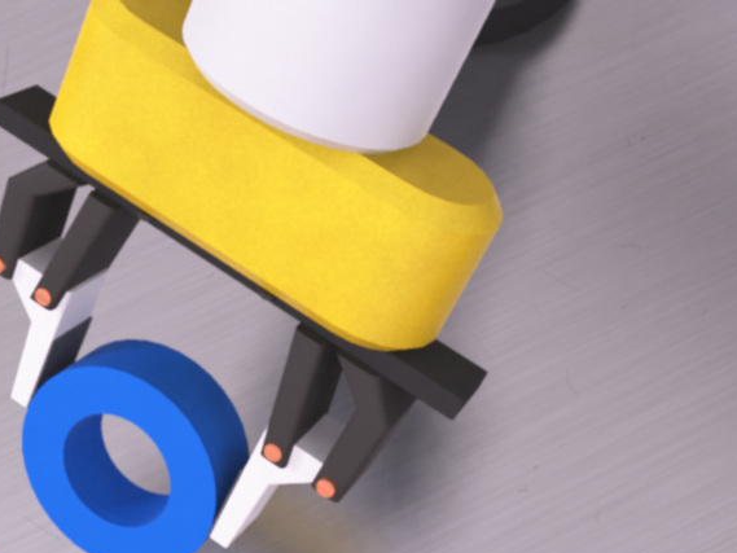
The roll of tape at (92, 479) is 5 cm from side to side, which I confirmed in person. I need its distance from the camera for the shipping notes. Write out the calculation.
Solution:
Actual size = 5.0 cm, as given
Opposite edges: (57, 374), (210, 527)
Size in the image = √((210 − 57)² + (527 − 374)²) = 216 px
Focal length ≈ 1420 px
Depth = focal length × actual size / size in the image = 1420 × 5.0 / 216 = 32.9 cm
